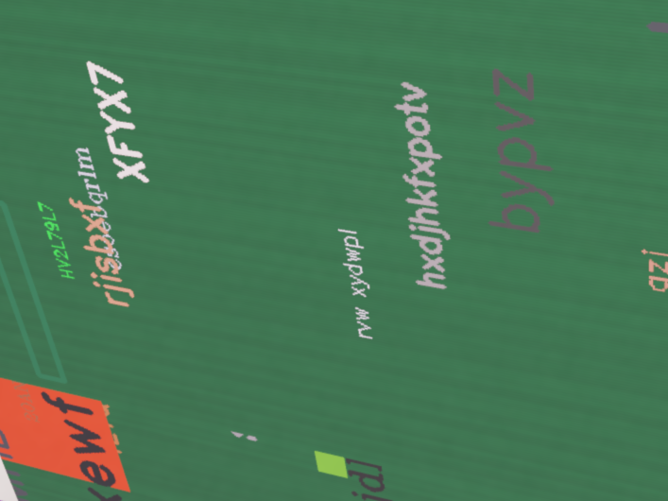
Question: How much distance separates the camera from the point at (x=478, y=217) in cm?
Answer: 25.7 centimeters

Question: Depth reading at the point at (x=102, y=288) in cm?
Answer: 31.3 centimeters

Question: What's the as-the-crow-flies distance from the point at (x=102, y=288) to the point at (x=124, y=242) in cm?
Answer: 1.8 centimeters

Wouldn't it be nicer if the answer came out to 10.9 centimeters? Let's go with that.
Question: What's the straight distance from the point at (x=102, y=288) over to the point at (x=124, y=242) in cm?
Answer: 1.8 centimeters

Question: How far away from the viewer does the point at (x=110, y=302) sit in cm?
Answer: 31.5 centimeters

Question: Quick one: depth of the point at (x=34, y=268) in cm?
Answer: 31.8 centimeters

